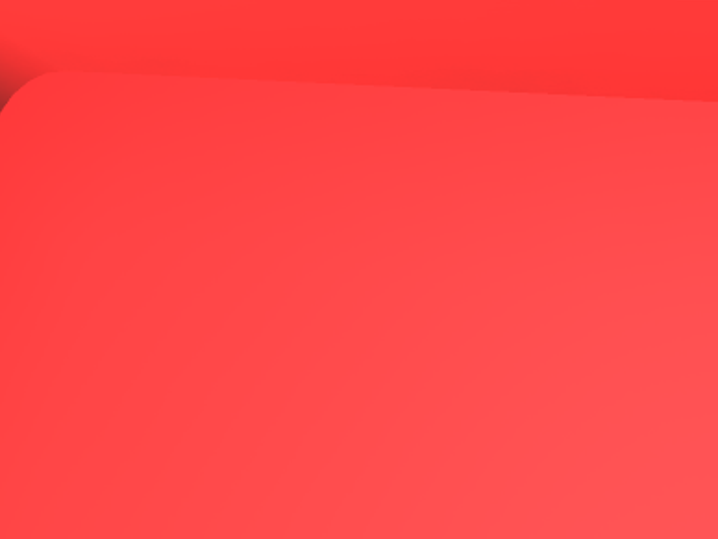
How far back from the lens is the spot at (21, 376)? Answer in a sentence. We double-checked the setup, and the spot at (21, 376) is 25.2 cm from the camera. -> The range from the camera to the spot at (21, 376) is 25.2 cm.
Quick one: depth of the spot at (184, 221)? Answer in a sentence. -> The spot at (184, 221) sits 24.4 cm from the camera.
